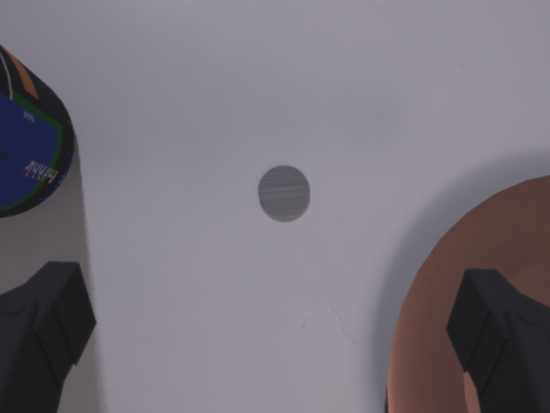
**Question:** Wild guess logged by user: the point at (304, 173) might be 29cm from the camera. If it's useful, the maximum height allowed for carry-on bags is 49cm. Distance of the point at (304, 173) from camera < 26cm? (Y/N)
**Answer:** Y

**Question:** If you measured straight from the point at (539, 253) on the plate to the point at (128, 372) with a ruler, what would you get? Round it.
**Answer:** approximately 20cm

